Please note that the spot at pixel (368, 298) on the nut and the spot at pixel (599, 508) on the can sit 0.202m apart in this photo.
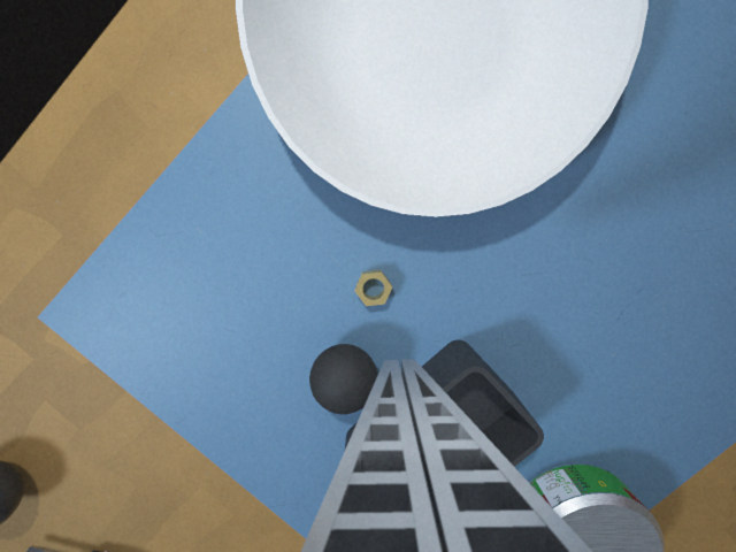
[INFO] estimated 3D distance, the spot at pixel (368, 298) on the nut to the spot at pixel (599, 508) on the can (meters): 0.202
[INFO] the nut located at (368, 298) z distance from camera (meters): 0.26
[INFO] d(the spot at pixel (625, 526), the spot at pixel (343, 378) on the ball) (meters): 0.21
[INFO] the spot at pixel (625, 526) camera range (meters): 0.258
